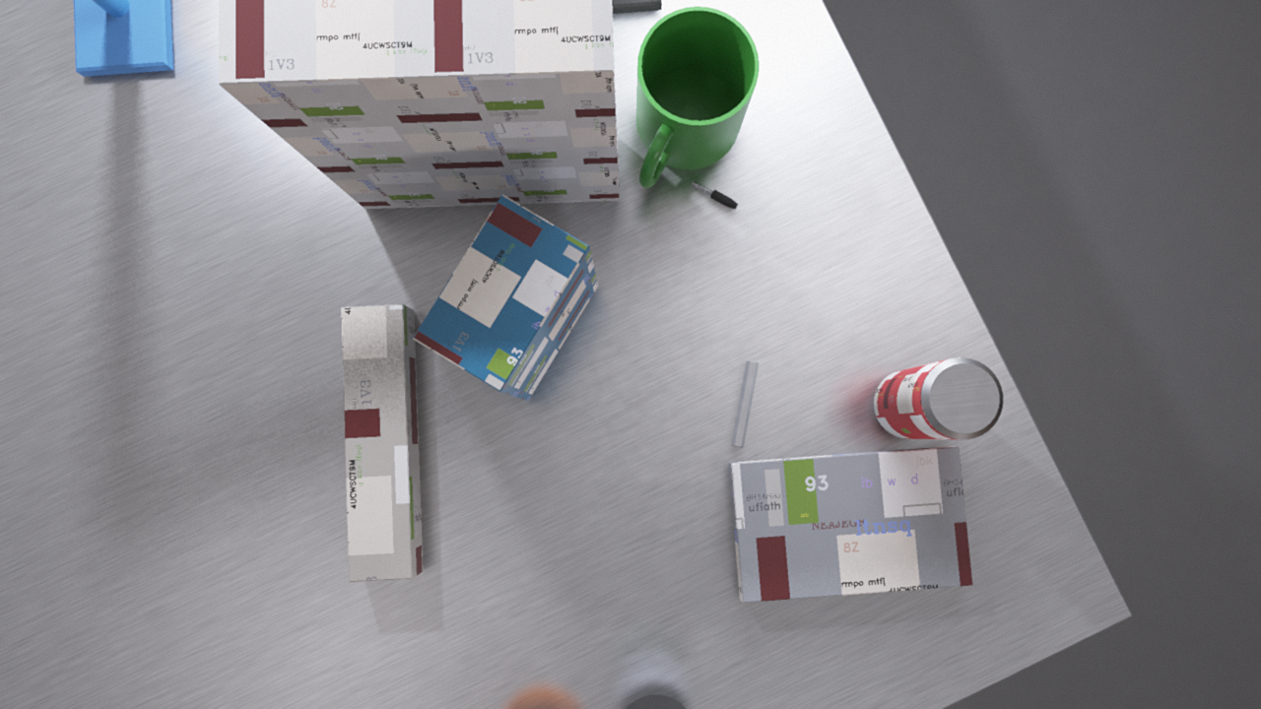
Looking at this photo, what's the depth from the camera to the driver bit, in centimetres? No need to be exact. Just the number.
77
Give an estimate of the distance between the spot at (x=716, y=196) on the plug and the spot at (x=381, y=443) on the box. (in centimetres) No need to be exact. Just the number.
32
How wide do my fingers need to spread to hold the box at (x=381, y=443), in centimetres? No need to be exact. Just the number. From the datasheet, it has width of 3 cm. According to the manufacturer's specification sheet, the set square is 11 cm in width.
3
